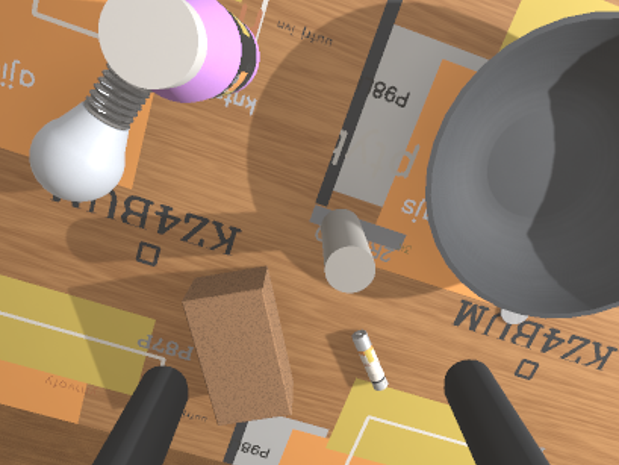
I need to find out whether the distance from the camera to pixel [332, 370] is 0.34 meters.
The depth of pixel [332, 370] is 0.321 meters.
